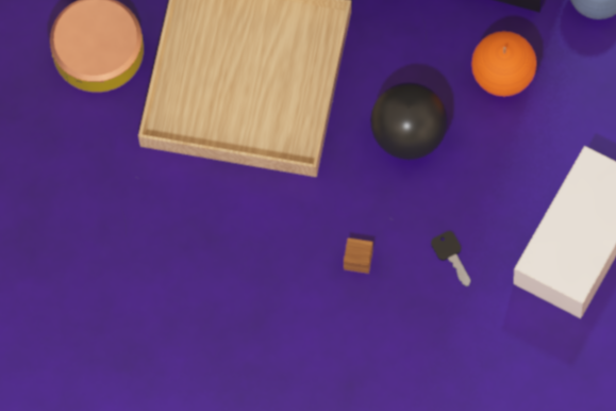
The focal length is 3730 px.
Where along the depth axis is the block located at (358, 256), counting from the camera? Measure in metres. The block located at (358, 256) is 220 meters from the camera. It looks closer to 3.4 meters, so I'd double-check that 220 meters.
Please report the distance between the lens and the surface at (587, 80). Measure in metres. 3.48 meters
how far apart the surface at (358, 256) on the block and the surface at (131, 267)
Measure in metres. 0.21 meters
